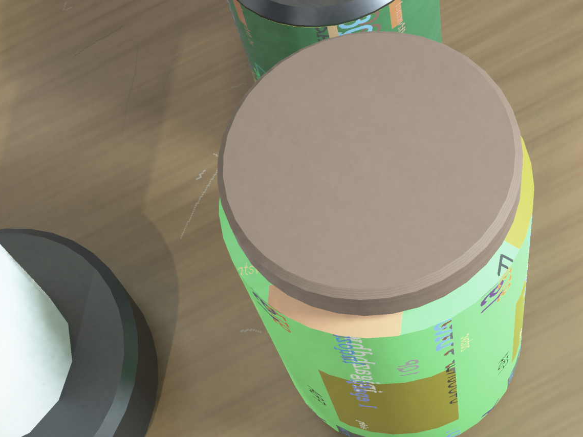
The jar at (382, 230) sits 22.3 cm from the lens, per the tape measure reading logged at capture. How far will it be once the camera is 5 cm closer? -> 17.3 cm.
